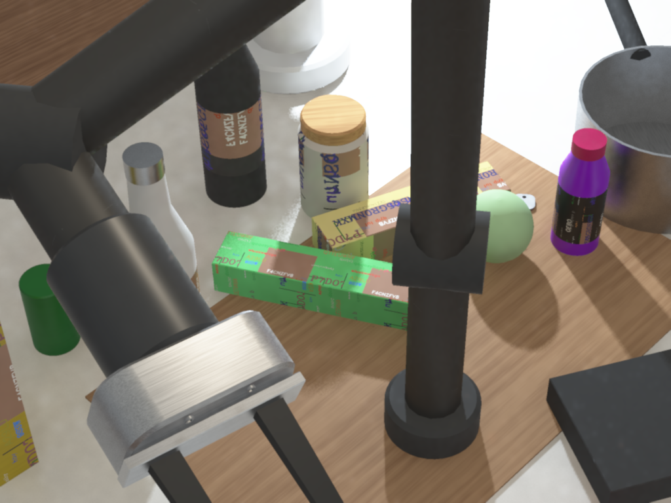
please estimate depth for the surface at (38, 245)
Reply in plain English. Relative to the camera, the surface at (38, 245) sits at a depth of 126.9 centimeters.
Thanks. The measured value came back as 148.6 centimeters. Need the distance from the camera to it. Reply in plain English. The range from the camera to the surface at (38, 245) is 148.6 centimeters.
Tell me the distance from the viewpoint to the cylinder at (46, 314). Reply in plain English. The range from the camera to the cylinder at (46, 314) is 132.6 centimeters.
